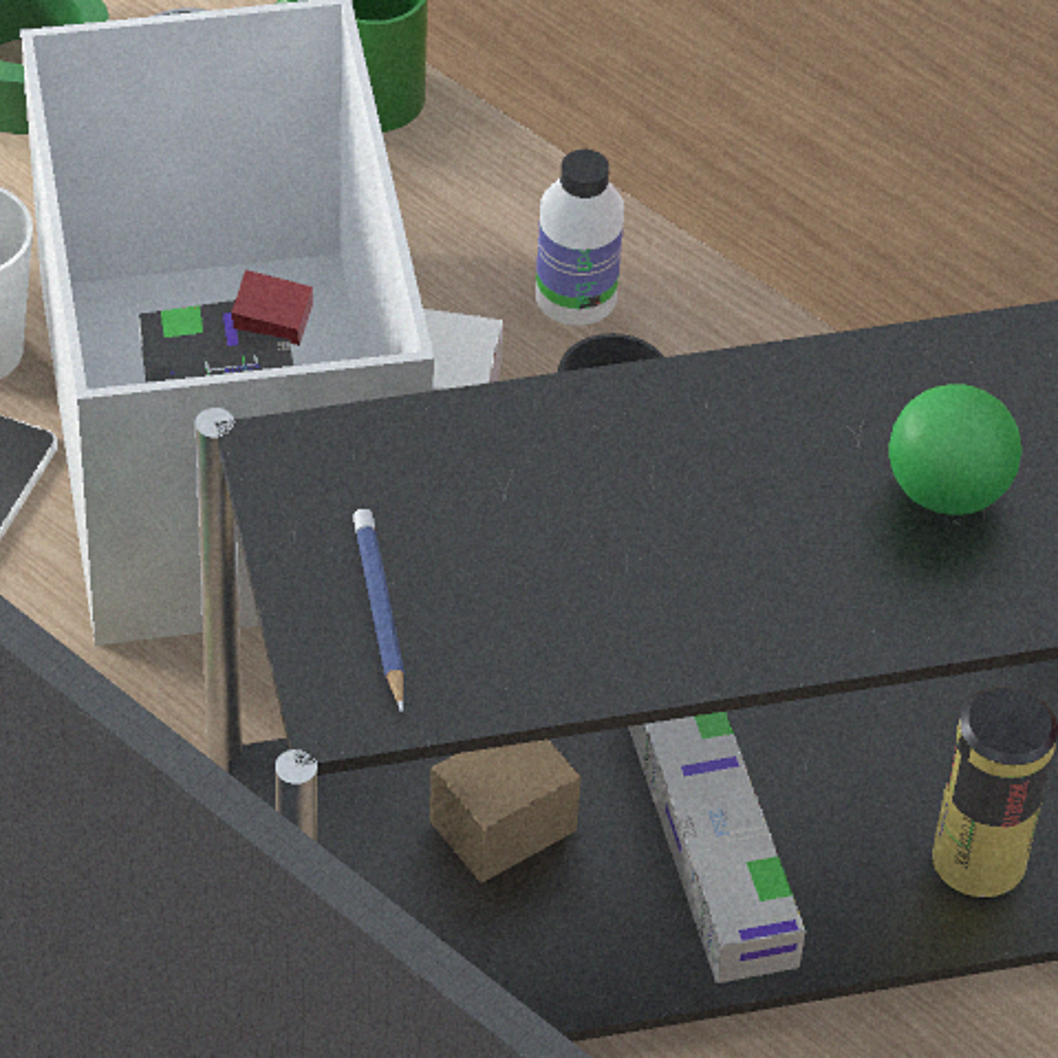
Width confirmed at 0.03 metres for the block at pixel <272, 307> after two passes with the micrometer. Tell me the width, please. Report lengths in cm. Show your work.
True span ≈ 3.0 cm (from the question)
So the width is 3.0 cm.
